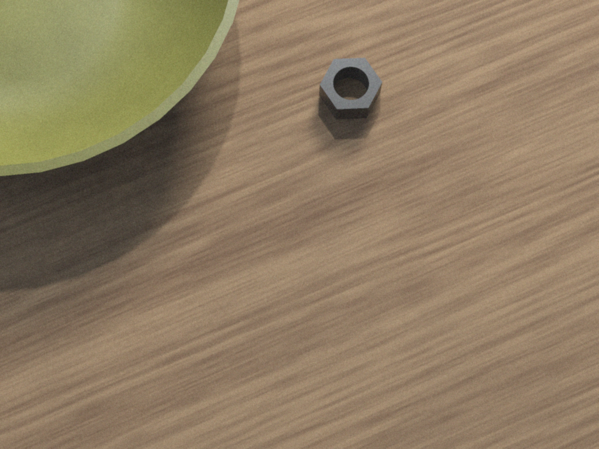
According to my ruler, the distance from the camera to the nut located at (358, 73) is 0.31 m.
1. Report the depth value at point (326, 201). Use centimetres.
30.5 centimetres.
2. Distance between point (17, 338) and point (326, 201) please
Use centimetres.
7.6 centimetres.
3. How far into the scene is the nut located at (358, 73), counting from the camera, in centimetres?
31 centimetres.
